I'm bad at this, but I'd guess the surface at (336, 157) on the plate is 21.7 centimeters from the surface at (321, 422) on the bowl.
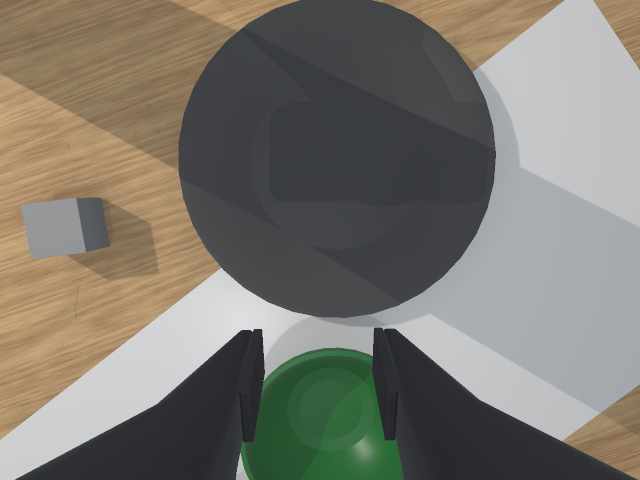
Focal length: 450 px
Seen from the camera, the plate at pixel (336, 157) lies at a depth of 29.1 centimeters.
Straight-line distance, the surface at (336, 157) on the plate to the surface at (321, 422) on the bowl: 18 centimeters.
